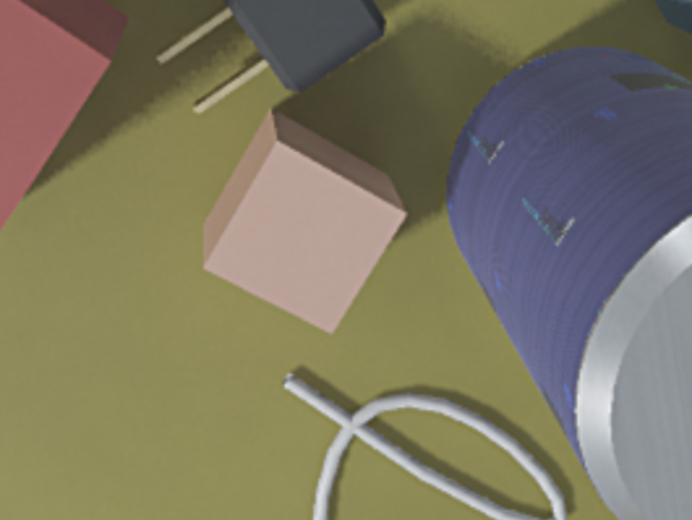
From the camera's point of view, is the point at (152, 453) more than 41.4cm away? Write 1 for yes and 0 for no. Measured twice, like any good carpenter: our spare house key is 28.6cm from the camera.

0

